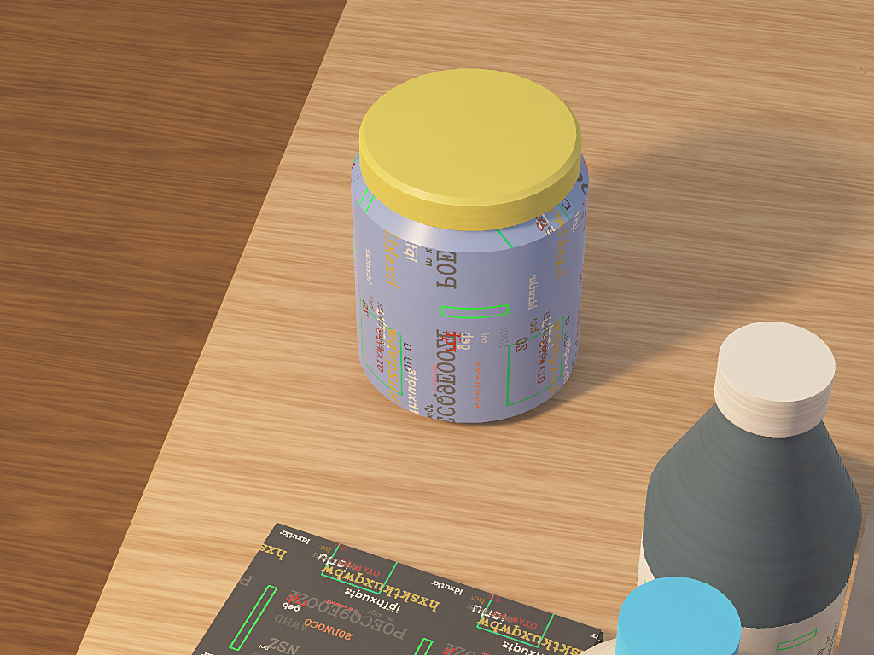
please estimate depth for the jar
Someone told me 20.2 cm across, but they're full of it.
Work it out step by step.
Physical size ≈ 8.4 cm
Edges: (353, 246), (584, 246)
Size in the image = 584 - 353 = 231 px
Focal length ≈ 1960 px
Depth = focal length × physical size / size in the image = 1960 × 8.4 / 231 = 71.3 cm
